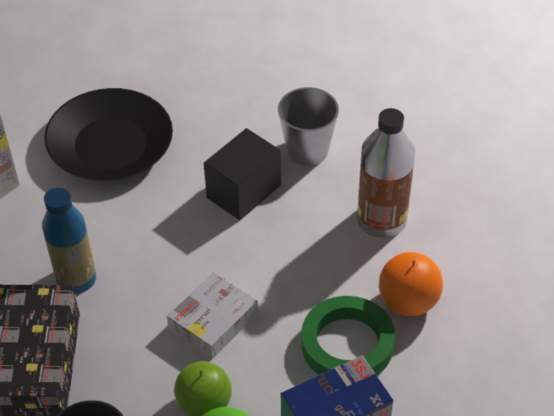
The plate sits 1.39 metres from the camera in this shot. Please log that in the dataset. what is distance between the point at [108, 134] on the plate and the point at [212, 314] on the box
0.3 metres
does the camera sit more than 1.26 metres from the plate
yes
